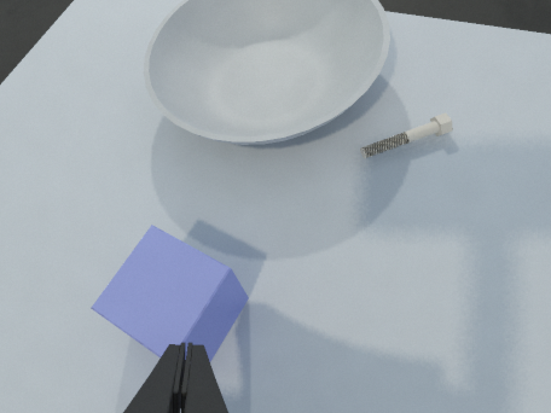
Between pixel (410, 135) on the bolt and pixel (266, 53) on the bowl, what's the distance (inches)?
Roughly 3.9 in.
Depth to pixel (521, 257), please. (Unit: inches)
Roughly 7.6 in.
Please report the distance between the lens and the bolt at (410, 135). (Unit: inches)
Roughly 8.6 in.
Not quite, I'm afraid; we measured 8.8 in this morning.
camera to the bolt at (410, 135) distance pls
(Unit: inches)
8.8 in.
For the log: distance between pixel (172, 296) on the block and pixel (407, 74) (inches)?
Roughly 7 in.
